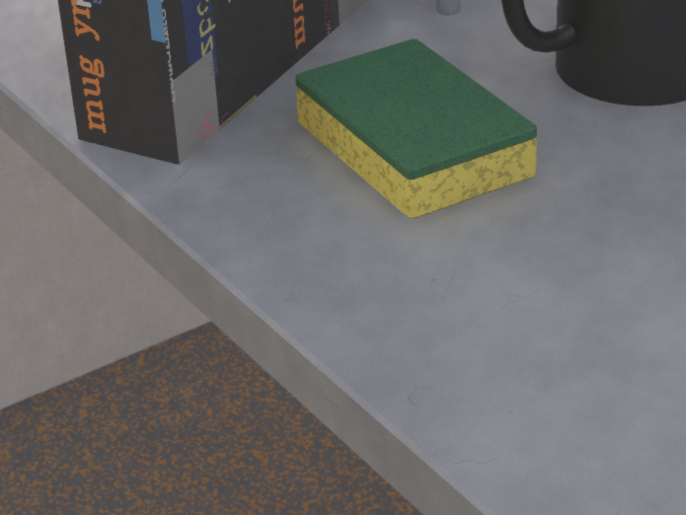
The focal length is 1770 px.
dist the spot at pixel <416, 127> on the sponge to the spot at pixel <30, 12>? Around 26.9cm.
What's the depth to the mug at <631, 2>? Around 79.5cm.
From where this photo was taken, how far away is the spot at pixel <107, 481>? Around 173cm.
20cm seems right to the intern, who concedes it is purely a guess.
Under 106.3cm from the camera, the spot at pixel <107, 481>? No.
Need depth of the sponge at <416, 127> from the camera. Around 76.3cm.
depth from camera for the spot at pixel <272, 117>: Around 82.8cm.
